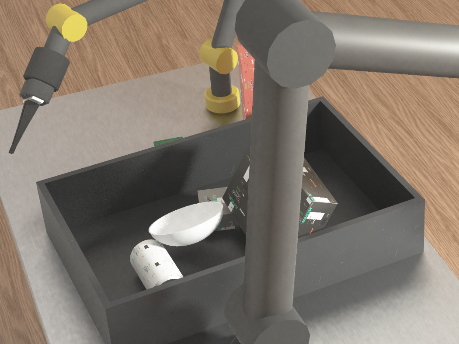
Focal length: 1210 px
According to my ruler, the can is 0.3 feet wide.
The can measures 0.3 feet across.
